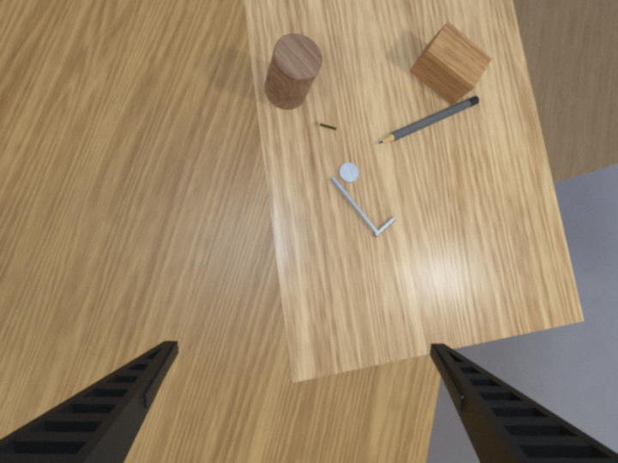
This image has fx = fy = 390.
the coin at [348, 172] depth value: 0.376 metres
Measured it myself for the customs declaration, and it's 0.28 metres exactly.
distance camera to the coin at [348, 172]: 0.28 metres
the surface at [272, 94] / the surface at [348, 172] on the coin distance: 0.075 metres
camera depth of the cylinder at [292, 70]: 0.236 metres
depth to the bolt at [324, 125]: 0.28 metres
